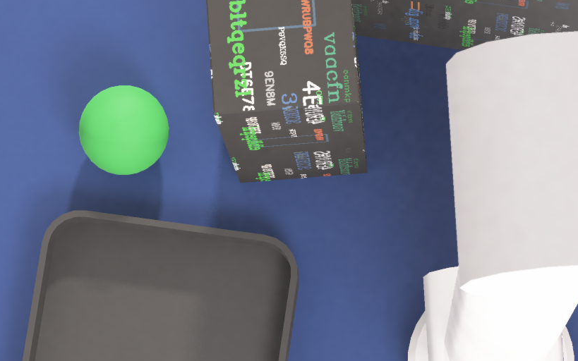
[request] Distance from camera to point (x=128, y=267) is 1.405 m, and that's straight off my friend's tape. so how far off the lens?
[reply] 1.405 m
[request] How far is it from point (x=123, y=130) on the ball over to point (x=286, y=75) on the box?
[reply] 0.167 m
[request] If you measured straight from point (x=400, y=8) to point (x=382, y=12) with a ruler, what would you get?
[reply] 0.017 m
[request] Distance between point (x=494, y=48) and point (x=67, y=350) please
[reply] 0.649 m
